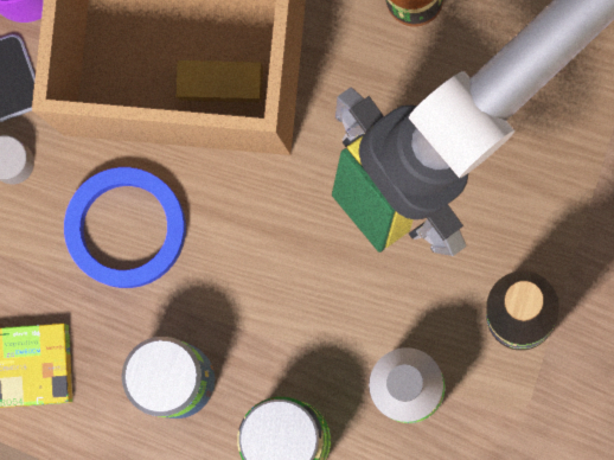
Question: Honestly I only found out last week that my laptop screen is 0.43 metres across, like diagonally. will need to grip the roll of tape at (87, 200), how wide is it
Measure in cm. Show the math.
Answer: Distance from the camera ≈ 241.7 cm
Opposite edges: (64, 228), (185, 228)
Size in pixels = 185 − 64 = 121 px
Focal length ≈ 2790 px
Actual size = distance from the camera × size in pixels ÷ focal length = 241.7 × 121 ÷ 2790 = 10.5 cm
